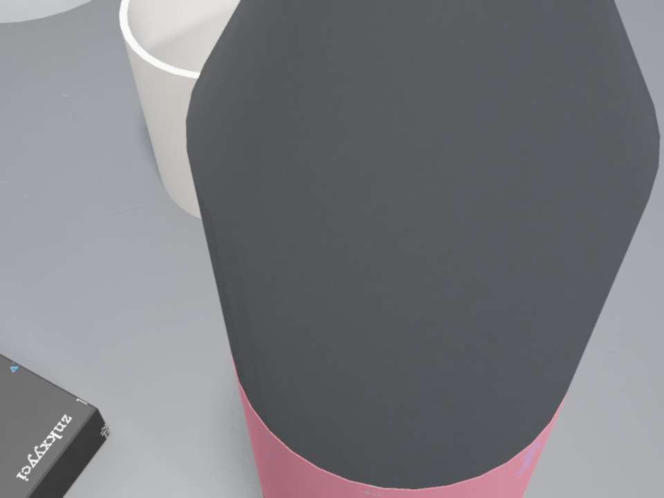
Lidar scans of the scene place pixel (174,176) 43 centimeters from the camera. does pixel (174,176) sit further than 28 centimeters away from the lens Yes.
